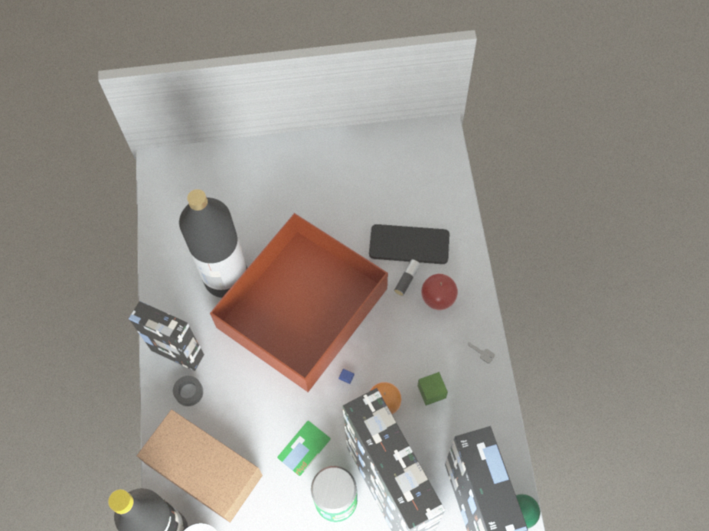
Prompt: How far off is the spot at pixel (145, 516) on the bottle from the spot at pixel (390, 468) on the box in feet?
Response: My estimate is 1.2 feet.

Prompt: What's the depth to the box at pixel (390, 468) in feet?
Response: Looks like 4.1 feet.

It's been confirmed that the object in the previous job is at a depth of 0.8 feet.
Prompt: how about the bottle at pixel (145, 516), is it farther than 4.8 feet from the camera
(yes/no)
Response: no

